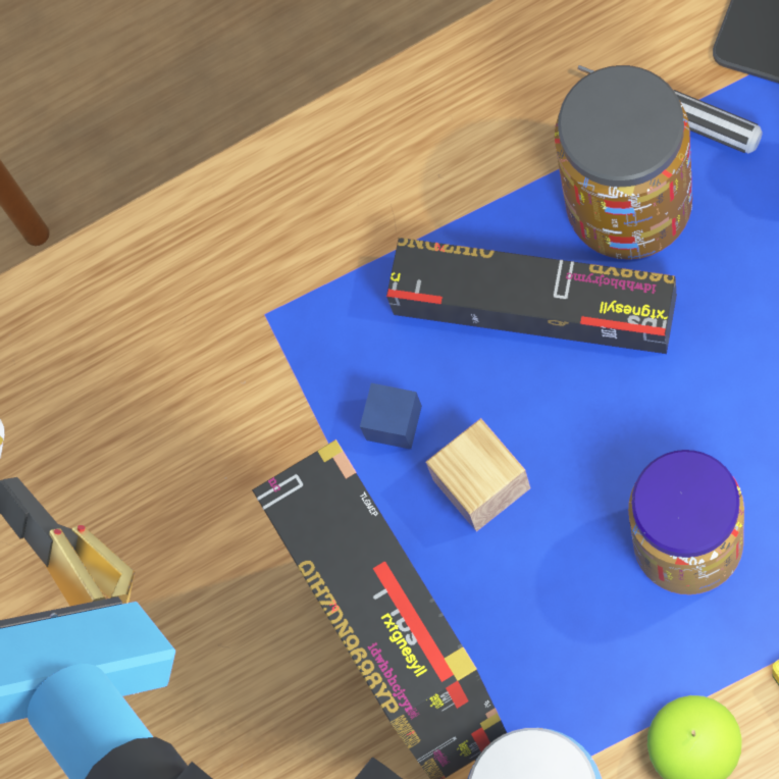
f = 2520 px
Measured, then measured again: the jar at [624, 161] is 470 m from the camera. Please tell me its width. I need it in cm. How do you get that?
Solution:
470 m can't be right, so I'll go by the picture.
Depth ≈ 161.6 cm
Opposite edges: (559, 165), (690, 159)
Size in pixels = √((690 − 559)² + (165 − 159)²) = 131 px
True size = depth × size in pixels / focal length = 161.6 × 131 / 2520 = 8.4 cm
